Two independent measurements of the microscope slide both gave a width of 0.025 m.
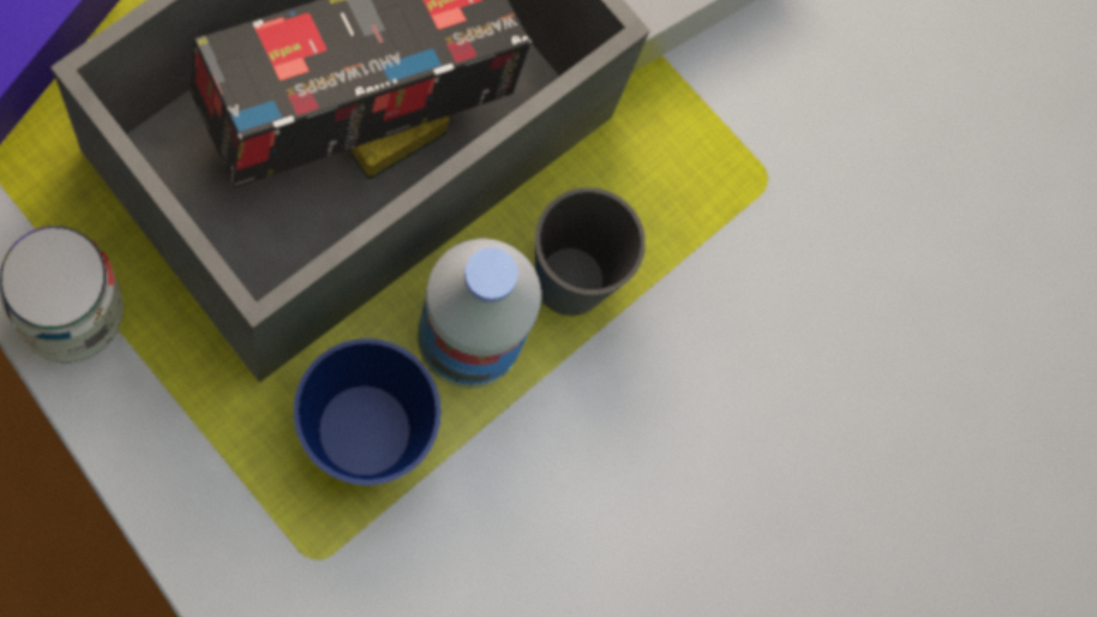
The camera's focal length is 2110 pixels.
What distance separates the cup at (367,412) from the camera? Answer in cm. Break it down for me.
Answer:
Physical size ≈ 9.1 cm
Endpoints: (302, 378), (432, 444)
Size in the image = √((432 − 302)² + (444 − 378)²) = 146 px
Depth = focal length × physical size ÷ size in the image = 2110 × 9.1 ÷ 146 = 131.5 cm
